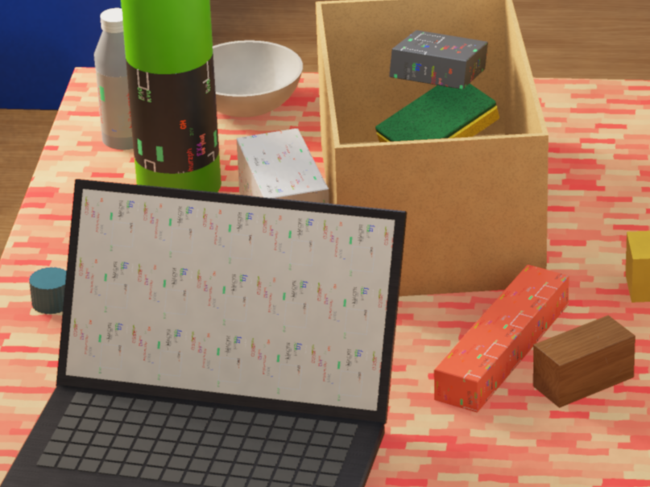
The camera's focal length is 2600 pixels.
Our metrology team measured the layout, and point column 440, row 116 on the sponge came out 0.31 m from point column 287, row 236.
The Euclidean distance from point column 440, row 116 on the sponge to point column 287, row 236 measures 0.31 m.
